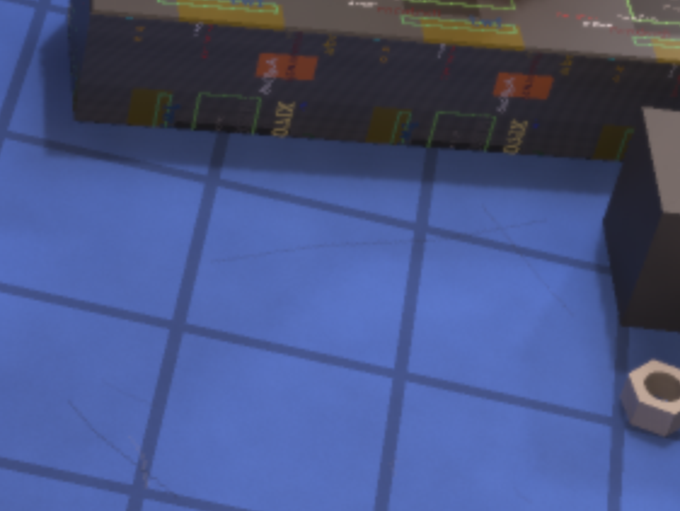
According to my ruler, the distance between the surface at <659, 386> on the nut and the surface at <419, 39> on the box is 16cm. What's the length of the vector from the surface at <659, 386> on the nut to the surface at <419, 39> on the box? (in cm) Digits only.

16

